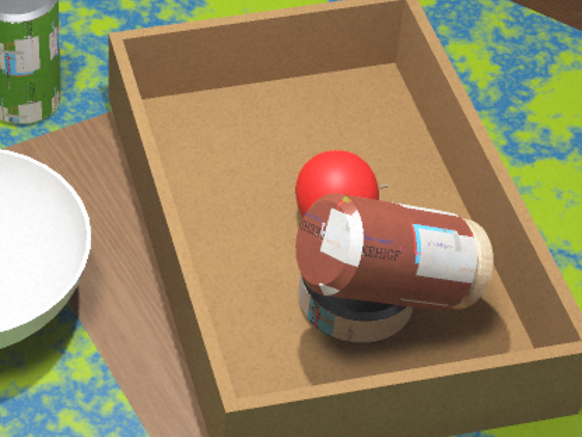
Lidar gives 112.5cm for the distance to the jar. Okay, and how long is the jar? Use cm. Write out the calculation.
Depth: about 112.5 cm, as given
Edges: (297, 239), (491, 265)
Size in pixels = sqrt((491 - 297)^2 + (265 - 239)^2) = 196 px
Focal length: about 1620 px
Physical size = depth * size in pixels / focal length = 112.5 * 196 / 1620 = 13.6 cm
